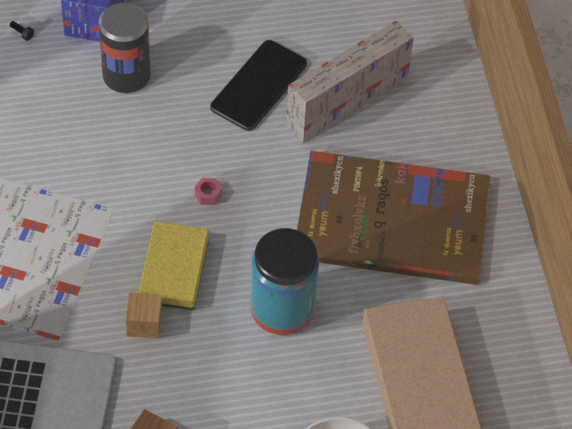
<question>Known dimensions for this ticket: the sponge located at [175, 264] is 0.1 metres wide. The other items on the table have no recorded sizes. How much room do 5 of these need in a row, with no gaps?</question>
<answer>0.5 metres</answer>
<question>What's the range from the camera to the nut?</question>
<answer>3.47 metres</answer>
